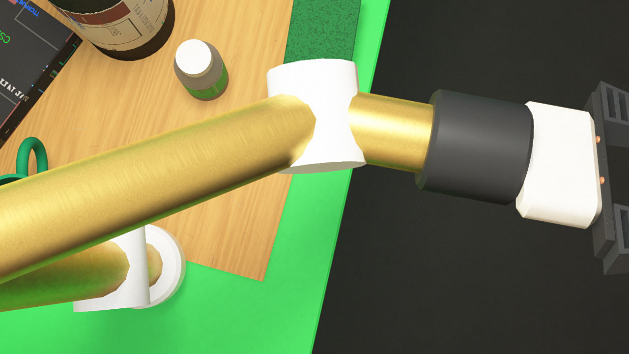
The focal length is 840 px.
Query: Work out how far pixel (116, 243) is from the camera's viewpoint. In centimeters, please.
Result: roughly 62.3 centimeters
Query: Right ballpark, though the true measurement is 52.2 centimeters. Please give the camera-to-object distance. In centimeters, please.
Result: 52.2 centimeters
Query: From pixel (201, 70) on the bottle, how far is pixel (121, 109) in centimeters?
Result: roughly 10.5 centimeters
